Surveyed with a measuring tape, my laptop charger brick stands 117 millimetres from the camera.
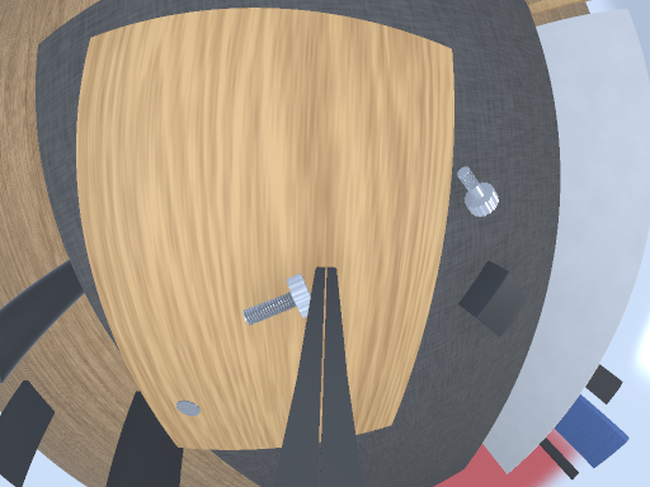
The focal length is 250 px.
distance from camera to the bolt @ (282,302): 163 millimetres.
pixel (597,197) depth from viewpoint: 243 millimetres.
